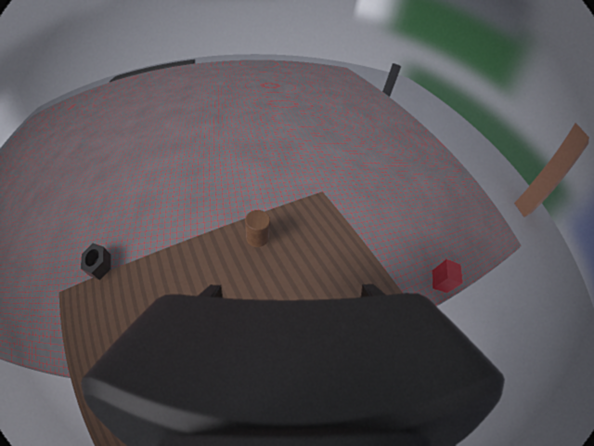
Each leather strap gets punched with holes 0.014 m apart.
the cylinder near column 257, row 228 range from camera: 0.237 m
